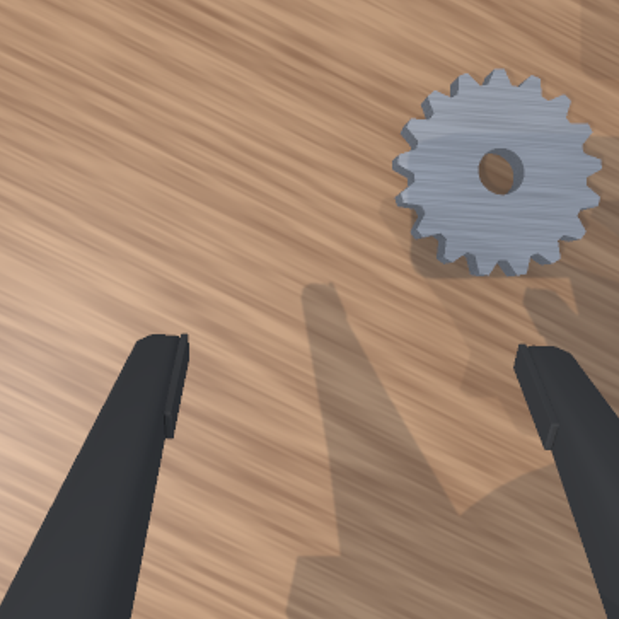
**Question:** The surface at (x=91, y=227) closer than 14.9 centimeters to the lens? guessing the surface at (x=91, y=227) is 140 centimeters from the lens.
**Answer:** no

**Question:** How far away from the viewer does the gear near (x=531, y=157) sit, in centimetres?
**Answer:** 20.5

